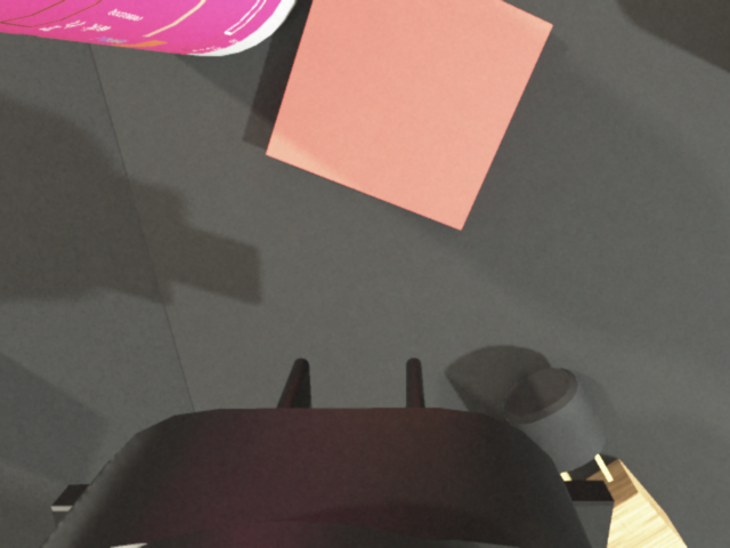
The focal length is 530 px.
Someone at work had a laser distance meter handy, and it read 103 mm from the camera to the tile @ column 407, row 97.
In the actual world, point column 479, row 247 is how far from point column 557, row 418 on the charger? 42 mm
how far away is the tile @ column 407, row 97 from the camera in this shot 103 mm
